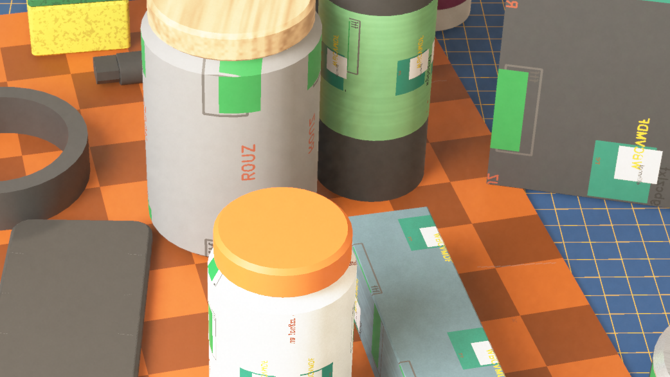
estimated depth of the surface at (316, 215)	27.3 inches
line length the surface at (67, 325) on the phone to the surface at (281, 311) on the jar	6.6 inches
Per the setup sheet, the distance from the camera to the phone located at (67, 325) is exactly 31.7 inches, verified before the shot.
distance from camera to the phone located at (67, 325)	31.7 inches
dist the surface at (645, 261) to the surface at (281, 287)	10.7 inches
